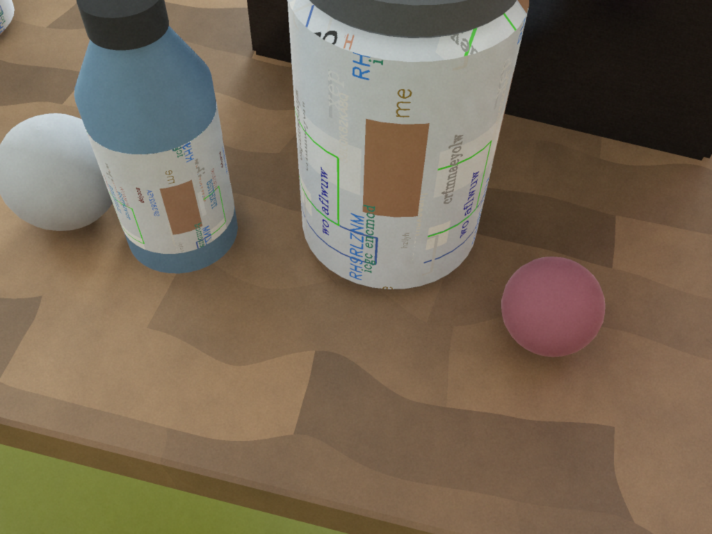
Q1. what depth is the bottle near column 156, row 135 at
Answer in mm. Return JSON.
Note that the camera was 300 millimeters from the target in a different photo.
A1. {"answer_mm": 269}

